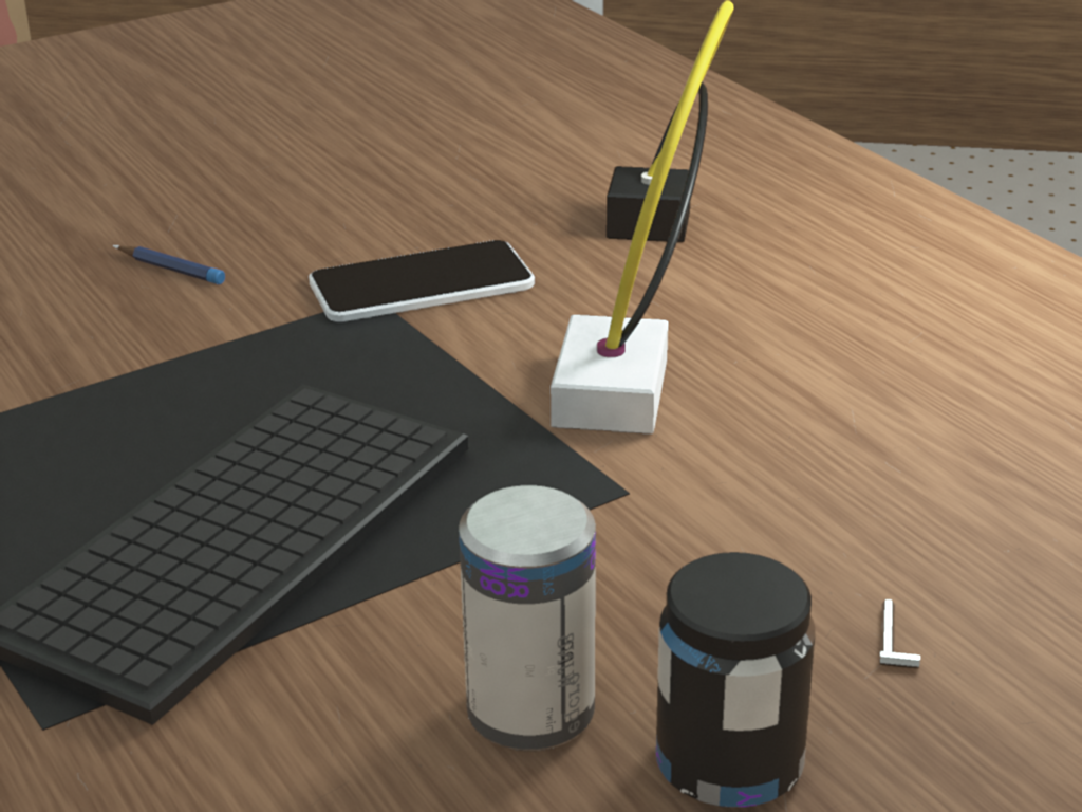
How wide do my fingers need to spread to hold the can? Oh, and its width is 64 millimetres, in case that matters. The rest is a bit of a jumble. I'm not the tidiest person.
64 millimetres
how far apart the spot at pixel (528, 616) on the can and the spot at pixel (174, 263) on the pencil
608 millimetres
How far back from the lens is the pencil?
1359 millimetres
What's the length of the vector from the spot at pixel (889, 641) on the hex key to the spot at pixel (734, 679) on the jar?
176 millimetres
